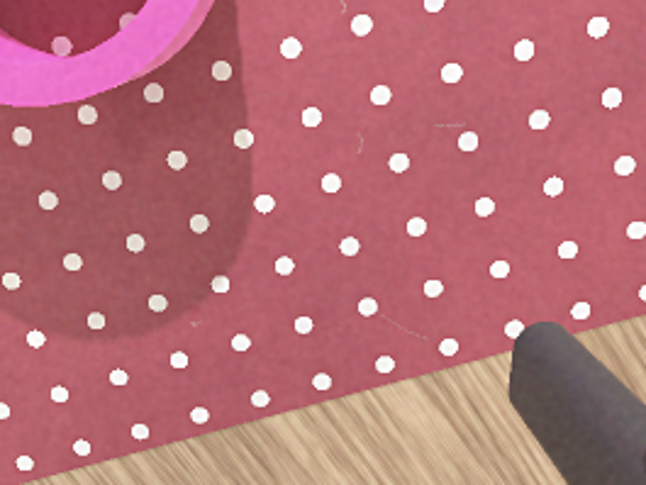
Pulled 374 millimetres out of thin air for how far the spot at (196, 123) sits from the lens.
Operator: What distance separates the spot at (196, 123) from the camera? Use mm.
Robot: 194 millimetres
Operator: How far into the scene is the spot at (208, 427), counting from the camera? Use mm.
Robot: 231 millimetres
